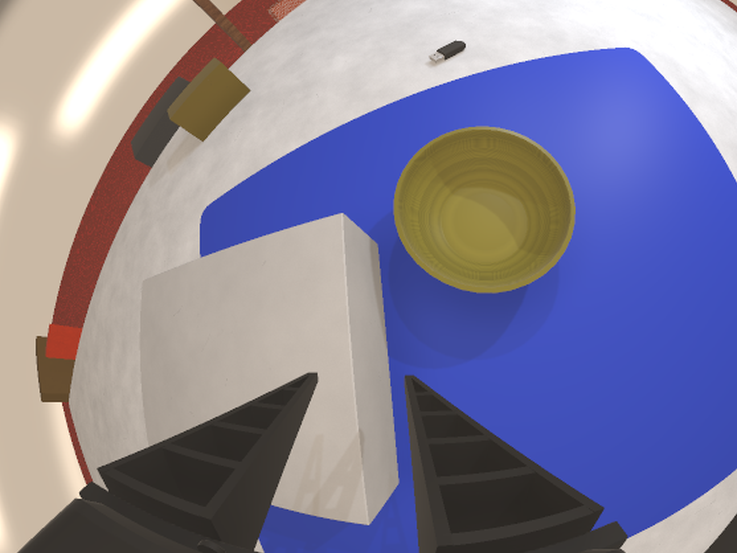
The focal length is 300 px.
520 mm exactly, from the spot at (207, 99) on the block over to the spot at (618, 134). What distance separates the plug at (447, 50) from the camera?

about 255 mm

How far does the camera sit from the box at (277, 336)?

about 183 mm

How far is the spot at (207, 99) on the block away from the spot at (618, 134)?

520 mm

